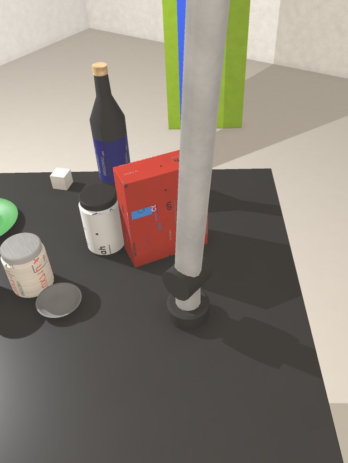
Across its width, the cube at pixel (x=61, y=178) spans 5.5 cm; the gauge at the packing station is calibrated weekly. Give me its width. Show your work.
Real size ≈ 5.5 cm (from the question)
Answer: 5.5 cm
